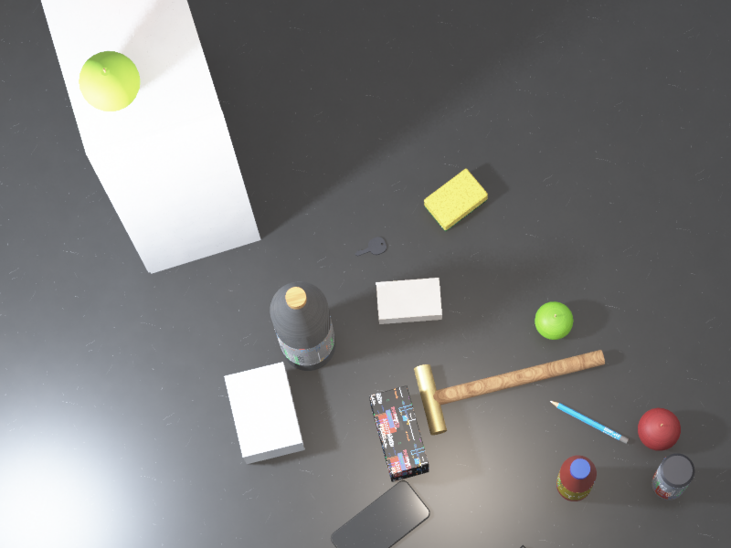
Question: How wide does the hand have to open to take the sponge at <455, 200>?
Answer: 0.06 m.

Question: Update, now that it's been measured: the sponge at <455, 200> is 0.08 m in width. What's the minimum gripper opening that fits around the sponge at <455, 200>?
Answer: 0.08 m.

